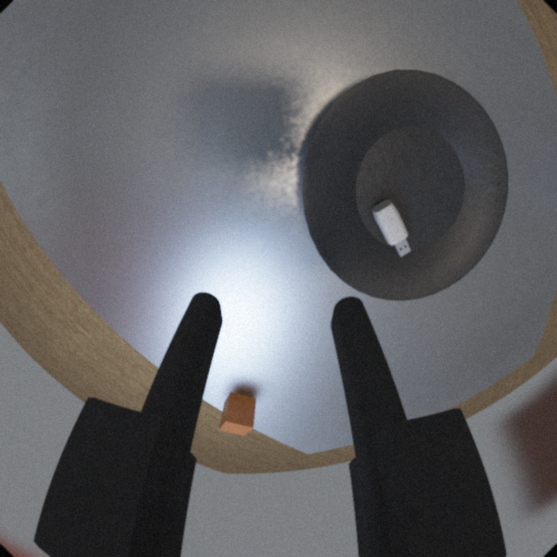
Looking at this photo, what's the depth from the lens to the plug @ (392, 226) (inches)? 5
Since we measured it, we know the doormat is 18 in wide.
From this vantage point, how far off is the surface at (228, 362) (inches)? 8.8
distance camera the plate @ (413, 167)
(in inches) 4.6
